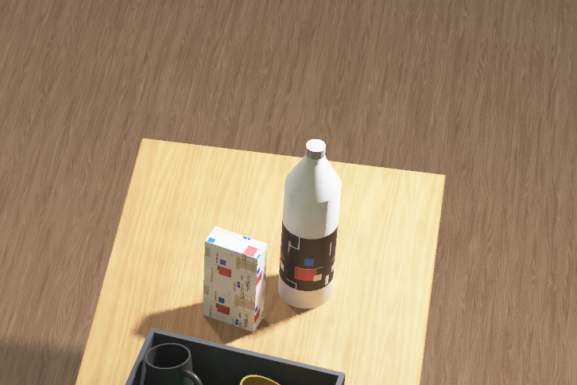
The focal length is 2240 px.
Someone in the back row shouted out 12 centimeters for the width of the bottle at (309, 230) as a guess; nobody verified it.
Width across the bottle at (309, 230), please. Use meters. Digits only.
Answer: 0.09
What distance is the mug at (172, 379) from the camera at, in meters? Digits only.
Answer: 3.26
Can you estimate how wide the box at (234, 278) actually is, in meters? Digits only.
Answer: 0.1
